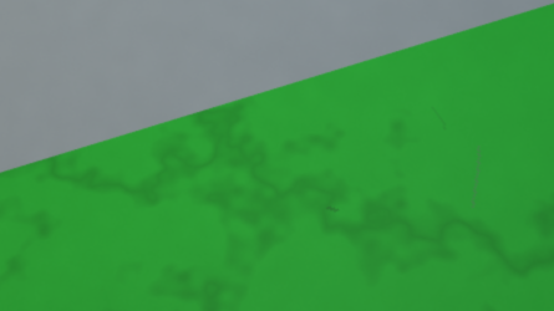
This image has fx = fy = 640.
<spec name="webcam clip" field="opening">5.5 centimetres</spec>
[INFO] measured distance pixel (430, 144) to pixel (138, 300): 9.3 centimetres
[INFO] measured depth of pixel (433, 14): 22.8 centimetres
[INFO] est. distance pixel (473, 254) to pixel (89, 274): 10 centimetres
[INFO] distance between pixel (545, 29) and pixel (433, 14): 3.8 centimetres
